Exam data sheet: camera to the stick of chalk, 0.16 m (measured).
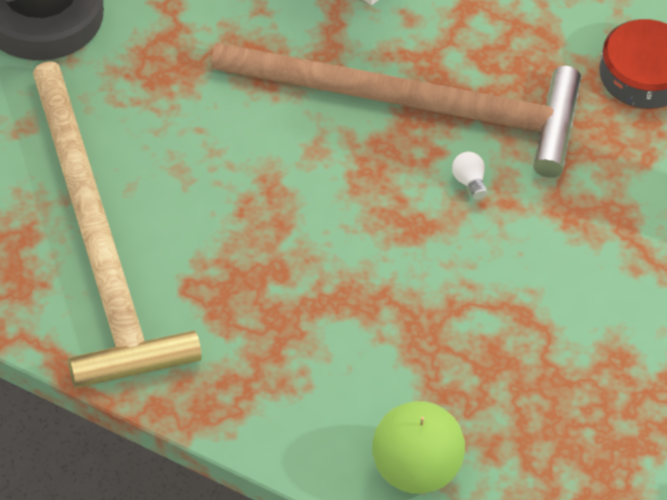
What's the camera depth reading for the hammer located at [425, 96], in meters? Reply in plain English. 2.78 m from the camera.
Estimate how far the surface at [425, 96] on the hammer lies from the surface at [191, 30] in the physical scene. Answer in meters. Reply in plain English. roughly 0.23 m
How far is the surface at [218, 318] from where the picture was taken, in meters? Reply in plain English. Somewhere near 2.65 m.
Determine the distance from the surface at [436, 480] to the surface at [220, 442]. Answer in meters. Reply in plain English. Straight line: 0.19 m.
